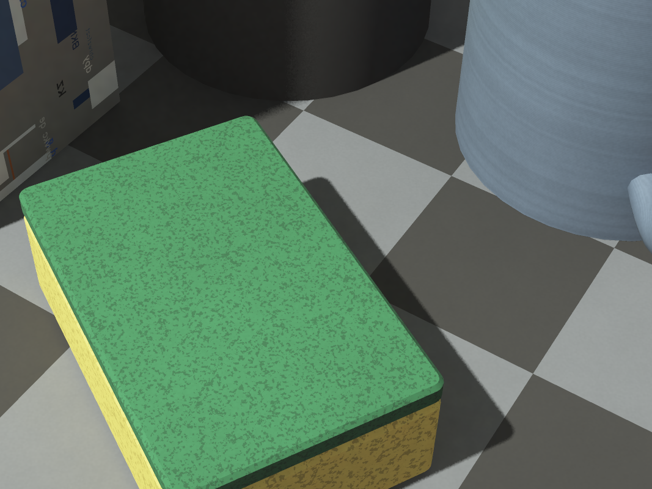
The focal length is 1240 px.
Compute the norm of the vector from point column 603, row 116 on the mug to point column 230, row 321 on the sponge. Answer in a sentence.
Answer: It comes to 0.103 metres.
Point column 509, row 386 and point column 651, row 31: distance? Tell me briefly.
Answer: Estimated: 0.086 metres.
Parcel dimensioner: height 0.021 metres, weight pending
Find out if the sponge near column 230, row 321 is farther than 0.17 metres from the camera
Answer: yep
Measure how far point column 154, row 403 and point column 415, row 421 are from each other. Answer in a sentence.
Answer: It comes to 0.053 metres.
